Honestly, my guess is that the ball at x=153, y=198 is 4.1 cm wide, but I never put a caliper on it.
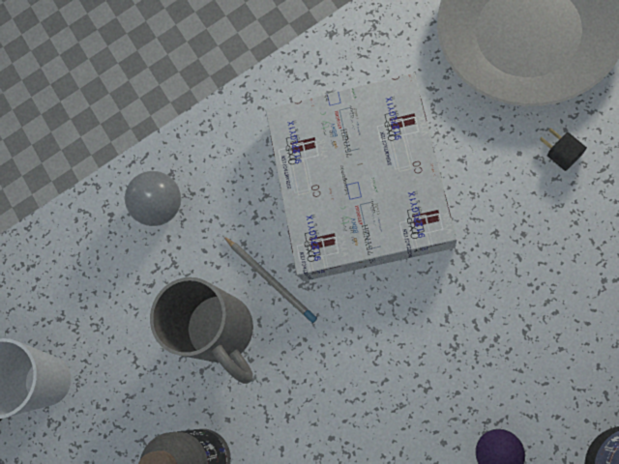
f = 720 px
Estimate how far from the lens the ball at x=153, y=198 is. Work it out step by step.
Real size ~ 5.4 cm
Opposite edges: (125, 198), (180, 198)
Size in the image = 180 - 125 = 55 px
Distance from the camera = focal length * real size / size in the image = 720 * 5.4 / 55 = 70.7 cm
